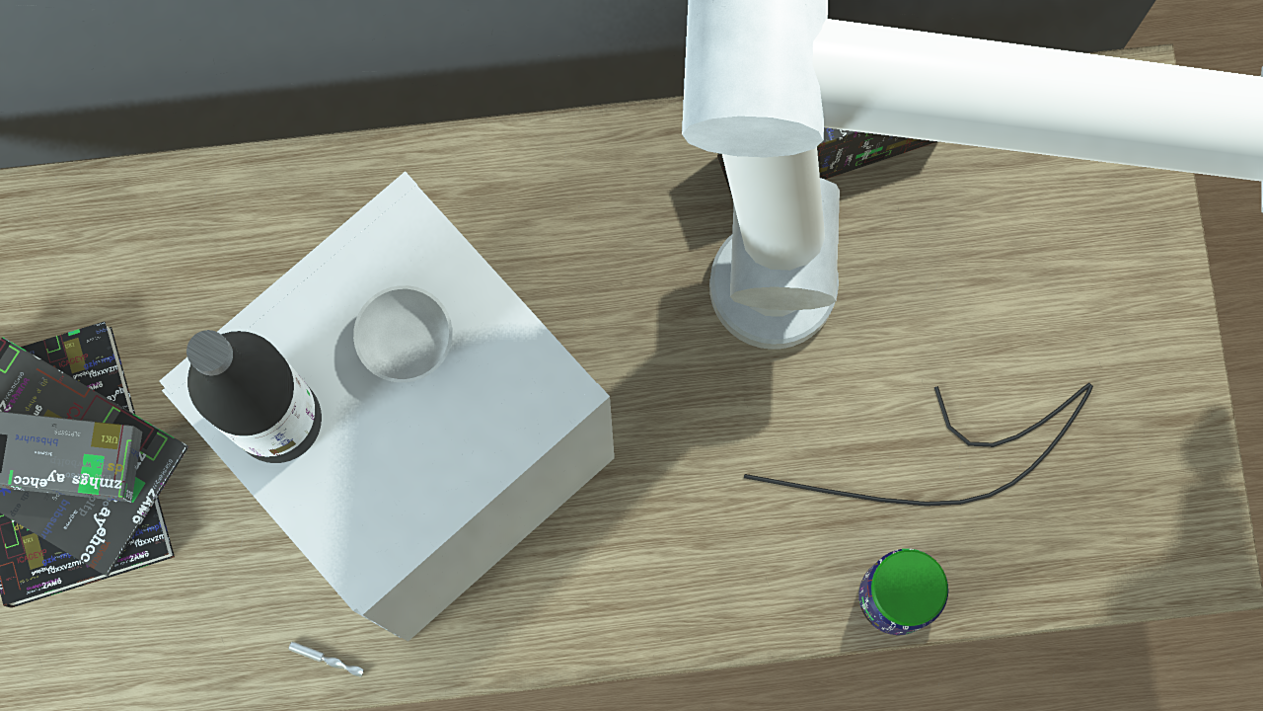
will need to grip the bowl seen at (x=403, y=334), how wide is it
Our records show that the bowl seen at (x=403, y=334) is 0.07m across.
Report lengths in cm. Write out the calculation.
True size ≈ 7.0 cm, as given
No estimate is needed, so the answer is 7.0 cm.
